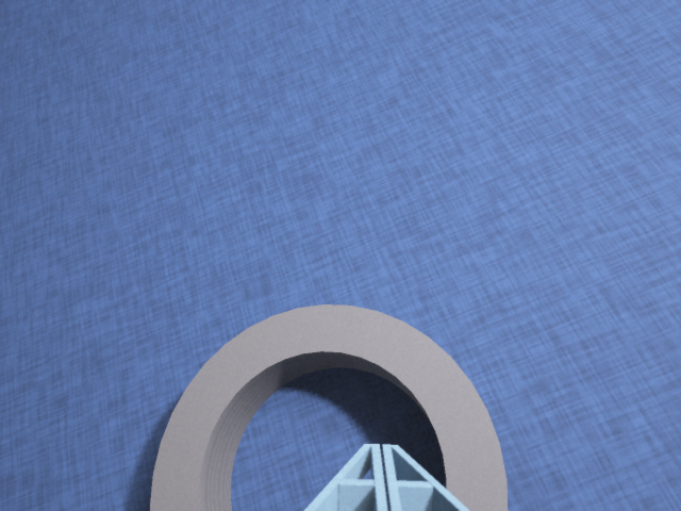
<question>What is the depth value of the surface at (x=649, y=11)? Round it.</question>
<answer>approximately 9 inches</answer>
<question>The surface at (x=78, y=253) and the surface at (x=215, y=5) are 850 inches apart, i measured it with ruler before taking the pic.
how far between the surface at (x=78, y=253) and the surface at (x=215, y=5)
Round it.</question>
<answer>I think there's been a mix-up: it looks like 7 inches, not 850 inches.</answer>
